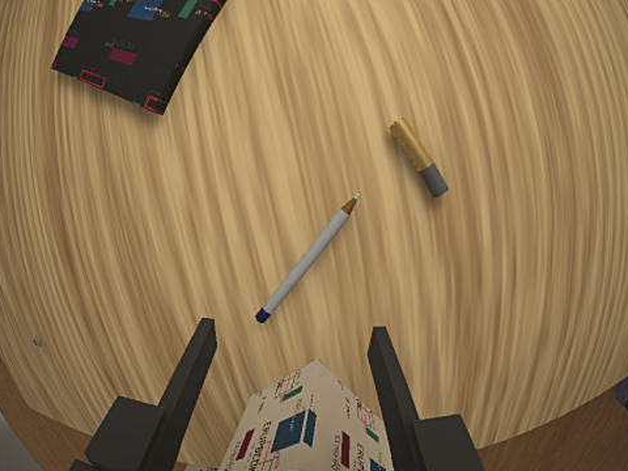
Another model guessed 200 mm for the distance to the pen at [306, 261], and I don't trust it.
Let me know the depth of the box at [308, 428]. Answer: About 116 mm
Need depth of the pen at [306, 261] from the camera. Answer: About 157 mm
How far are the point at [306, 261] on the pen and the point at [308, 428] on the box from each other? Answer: About 87 mm
